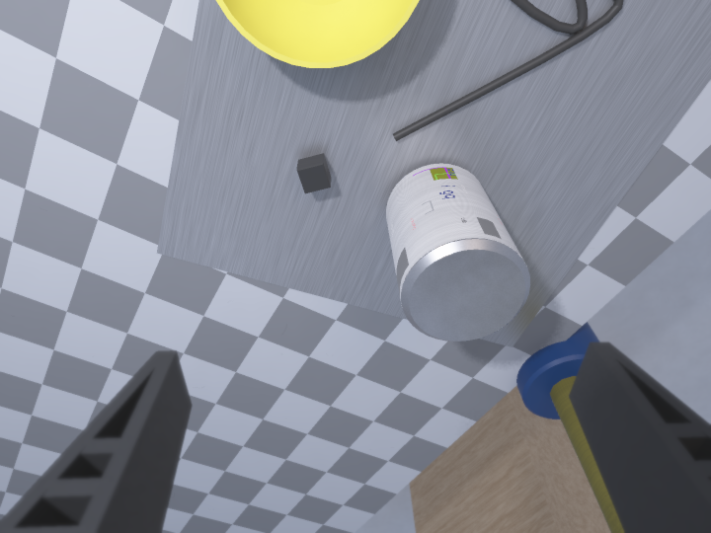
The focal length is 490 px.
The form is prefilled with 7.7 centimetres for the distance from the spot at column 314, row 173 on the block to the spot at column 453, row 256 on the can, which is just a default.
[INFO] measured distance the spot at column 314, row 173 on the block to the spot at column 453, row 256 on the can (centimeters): 12
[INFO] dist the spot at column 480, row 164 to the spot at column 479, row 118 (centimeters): 3.3
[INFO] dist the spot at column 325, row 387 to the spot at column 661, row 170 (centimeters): 33.7
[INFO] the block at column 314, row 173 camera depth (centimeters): 33
